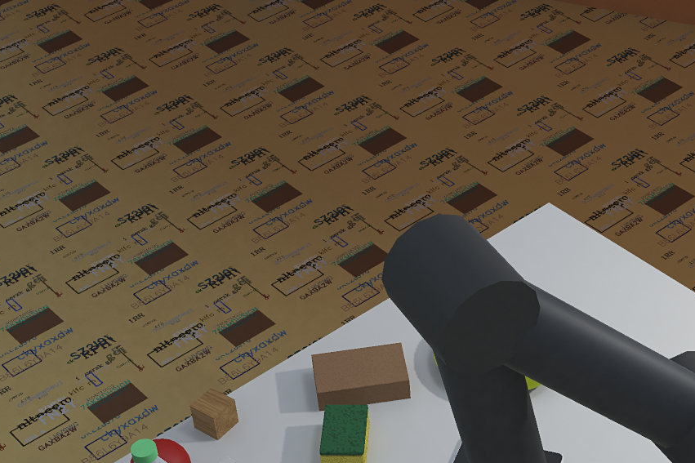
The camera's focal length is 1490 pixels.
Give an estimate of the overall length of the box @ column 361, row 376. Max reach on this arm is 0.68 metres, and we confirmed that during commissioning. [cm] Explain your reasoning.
Distance ≈ 207.9 cm
Edges: (315, 382), (407, 369)
Span in pixels = √((407 − 315)² + (382 − 369)²) = 93 px
True span = distance × span in pixels / focal length = 207.9 × 93 / 1490 = 13.0 cm
